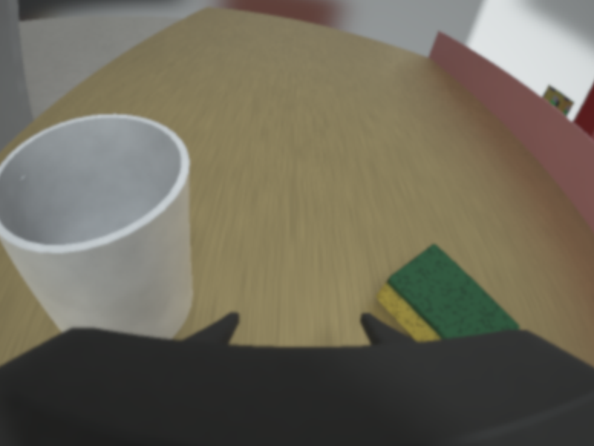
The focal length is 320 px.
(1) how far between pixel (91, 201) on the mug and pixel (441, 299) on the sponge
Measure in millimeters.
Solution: 221mm
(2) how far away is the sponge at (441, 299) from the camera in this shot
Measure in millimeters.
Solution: 185mm
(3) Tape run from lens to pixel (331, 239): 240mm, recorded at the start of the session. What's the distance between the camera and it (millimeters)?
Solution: 240mm
